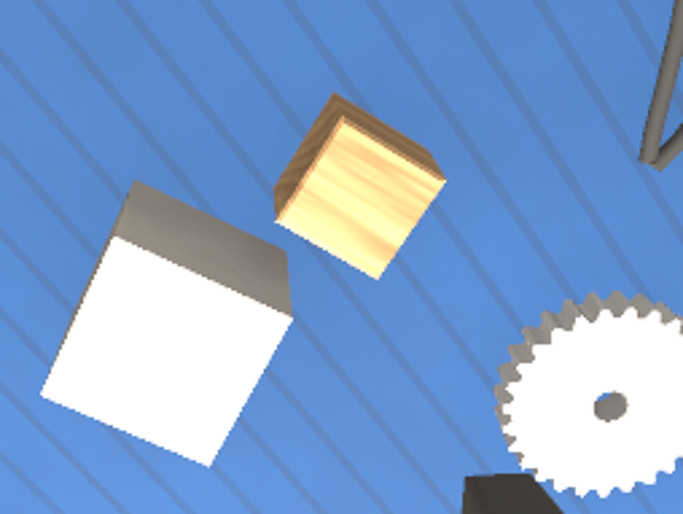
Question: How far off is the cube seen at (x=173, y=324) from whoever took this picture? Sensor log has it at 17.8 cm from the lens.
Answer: 17.8 cm

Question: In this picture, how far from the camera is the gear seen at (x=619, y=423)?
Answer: about 22.1 cm

